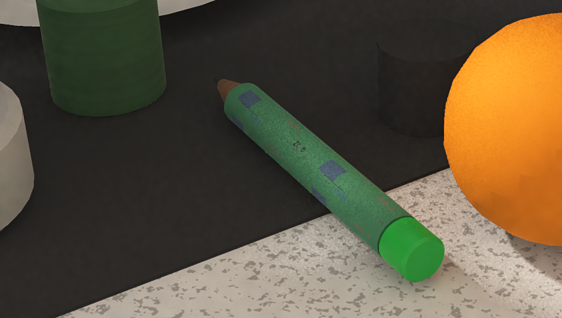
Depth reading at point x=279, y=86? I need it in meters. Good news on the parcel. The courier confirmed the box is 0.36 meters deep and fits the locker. 0.503 meters.
